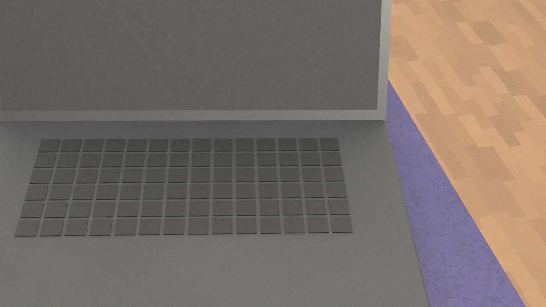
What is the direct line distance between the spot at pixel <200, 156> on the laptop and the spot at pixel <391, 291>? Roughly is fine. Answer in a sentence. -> Taking depth into account, the spot at pixel <200, 156> on the laptop and the spot at pixel <391, 291> are 0.2m apart.
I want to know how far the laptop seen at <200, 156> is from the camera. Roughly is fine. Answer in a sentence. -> Seen from the camera, the laptop seen at <200, 156> lies at a depth of 0.63m.
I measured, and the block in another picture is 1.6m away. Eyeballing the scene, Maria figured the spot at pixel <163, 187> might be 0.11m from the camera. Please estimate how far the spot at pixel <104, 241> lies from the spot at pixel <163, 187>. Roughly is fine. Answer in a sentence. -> A string stretched from the spot at pixel <104, 241> to the spot at pixel <163, 187> would measure 0.07m.
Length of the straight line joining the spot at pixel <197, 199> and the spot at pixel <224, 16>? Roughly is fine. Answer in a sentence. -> The spot at pixel <197, 199> and the spot at pixel <224, 16> are 0.17m apart.
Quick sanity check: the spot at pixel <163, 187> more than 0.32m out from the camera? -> yes
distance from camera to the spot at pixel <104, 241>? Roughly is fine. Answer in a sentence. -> The range from the camera to the spot at pixel <104, 241> is 0.56m.
